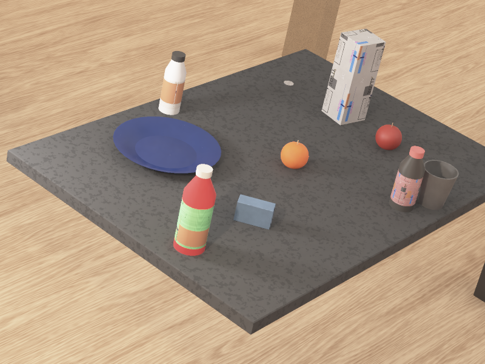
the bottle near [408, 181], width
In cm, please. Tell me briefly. The bottle near [408, 181] measures 5 cm across.
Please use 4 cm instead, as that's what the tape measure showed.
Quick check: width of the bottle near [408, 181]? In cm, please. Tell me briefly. In reality, the bottle near [408, 181] is 4 cm wide.
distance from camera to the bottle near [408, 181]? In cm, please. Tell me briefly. Along the camera's viewing axis, the bottle near [408, 181] is 203 cm out.
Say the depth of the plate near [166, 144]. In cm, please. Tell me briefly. The plate near [166, 144] is at a depth of 209 cm.
